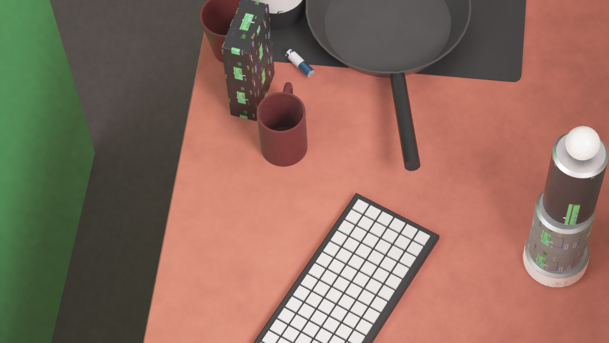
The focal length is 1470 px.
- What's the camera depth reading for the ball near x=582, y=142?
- 5.6 ft.
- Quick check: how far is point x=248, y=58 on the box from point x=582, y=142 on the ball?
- 1.6 ft.
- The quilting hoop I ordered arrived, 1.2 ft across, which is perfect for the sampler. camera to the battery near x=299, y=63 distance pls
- 7 ft.
